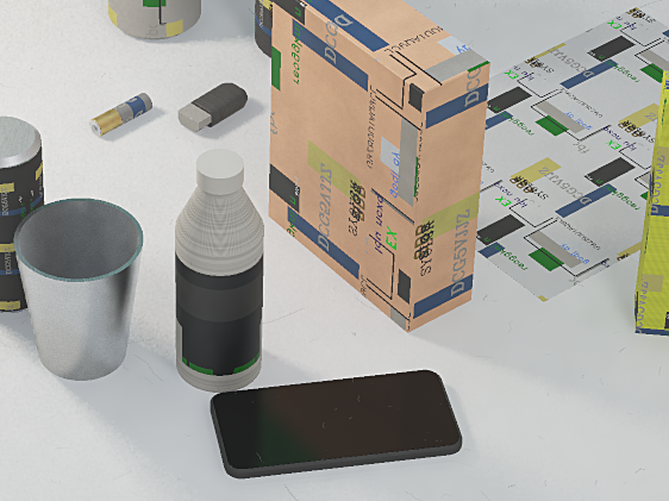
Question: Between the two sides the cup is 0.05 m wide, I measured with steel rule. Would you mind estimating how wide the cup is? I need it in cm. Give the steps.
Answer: Physical size = 5.0 cm (from the question)
No estimate is needed, so the answer is 5.0 cm.
